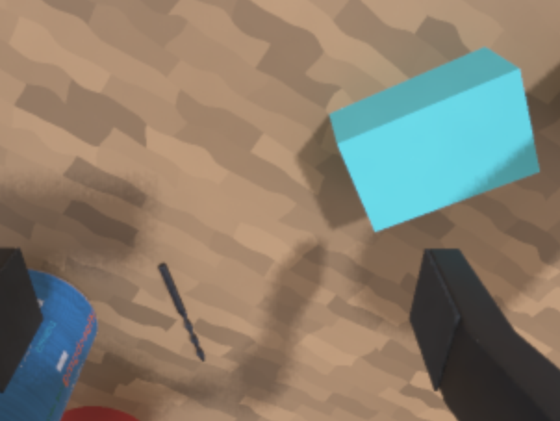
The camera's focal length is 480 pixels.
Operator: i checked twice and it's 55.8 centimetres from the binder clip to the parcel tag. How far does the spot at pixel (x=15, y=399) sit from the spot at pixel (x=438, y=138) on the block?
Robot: ~15 centimetres
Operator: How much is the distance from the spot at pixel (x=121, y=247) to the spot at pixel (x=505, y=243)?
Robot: ~15 centimetres
